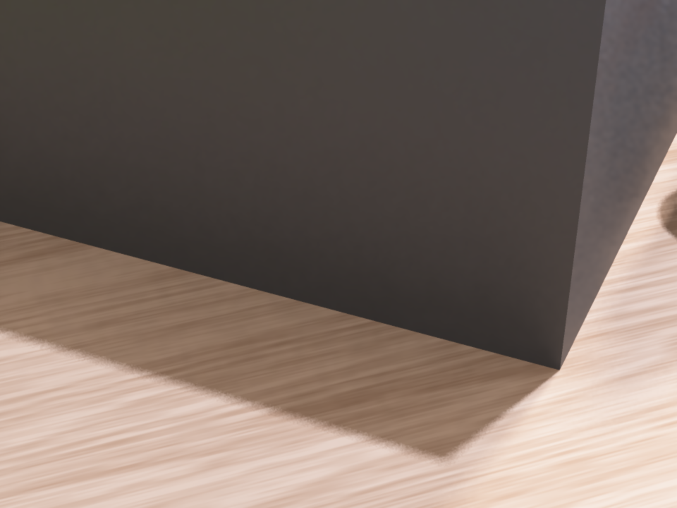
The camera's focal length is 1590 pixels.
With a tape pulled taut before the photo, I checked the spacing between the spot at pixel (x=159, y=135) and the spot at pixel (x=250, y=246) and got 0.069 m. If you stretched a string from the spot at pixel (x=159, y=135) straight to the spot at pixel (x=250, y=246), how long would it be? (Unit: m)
0.069 m.
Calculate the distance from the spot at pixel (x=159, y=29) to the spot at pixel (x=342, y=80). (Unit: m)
0.09 m.
